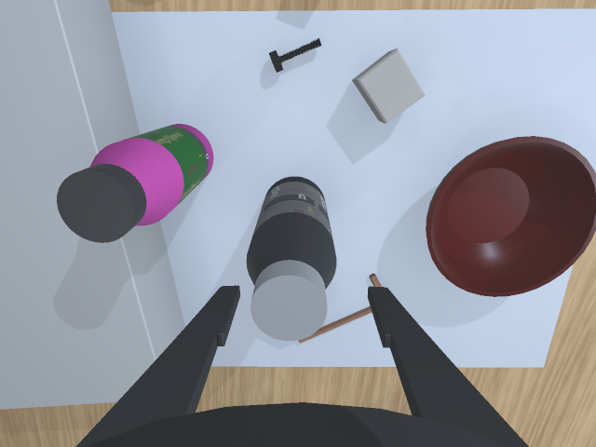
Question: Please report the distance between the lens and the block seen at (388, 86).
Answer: 0.213 m

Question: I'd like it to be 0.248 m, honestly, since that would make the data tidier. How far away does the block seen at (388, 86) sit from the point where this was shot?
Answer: 0.213 m

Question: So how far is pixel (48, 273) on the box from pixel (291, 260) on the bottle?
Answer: 0.164 m

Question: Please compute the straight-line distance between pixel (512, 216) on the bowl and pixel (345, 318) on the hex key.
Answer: 0.143 m

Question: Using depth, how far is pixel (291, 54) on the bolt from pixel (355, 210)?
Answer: 0.112 m

